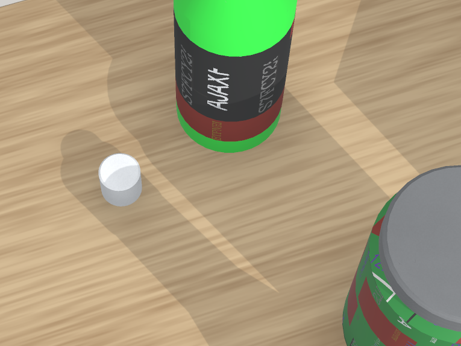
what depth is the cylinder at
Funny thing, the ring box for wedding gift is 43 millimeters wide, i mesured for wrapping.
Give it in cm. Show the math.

Physical size ≈ 2.4 cm
Edges: (100, 183), (140, 176)
Apparent size = √((140 - 100)² + (183 - 176)²) = 41 px
Focal length ≈ 1100 px
Distance from the camera = focal length × physical size / apparent size = 1100 × 2.4 / 41 = 64.4 cm
